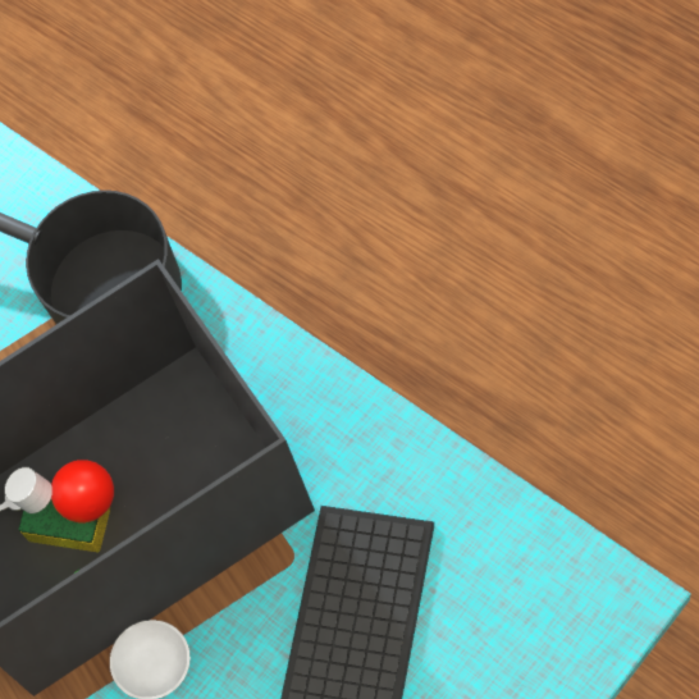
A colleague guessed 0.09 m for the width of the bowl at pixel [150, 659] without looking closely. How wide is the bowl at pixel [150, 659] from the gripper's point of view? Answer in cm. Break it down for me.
Distance from the camera ≈ 209.4 cm
Edge pixels: (110, 660), (188, 660)
Apparent size = 188 - 110 = 78 px
Focal length ≈ 1880 px
Real size = distance from the camera * apparent size / focal length = 209.4 * 78 / 1880 = 8.7 cm
